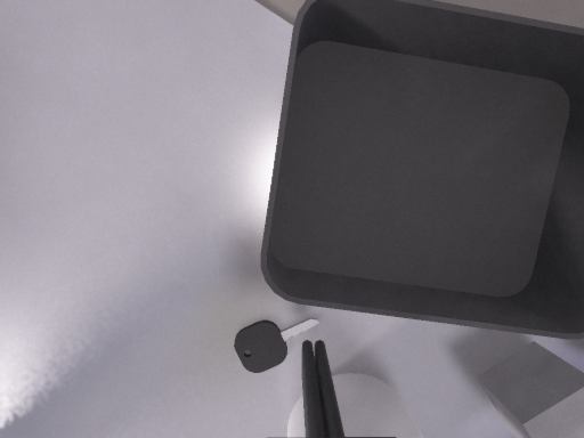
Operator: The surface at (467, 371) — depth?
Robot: I'd say 197 mm.
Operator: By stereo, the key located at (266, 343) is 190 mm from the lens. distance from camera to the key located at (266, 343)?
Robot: It's 190 mm.
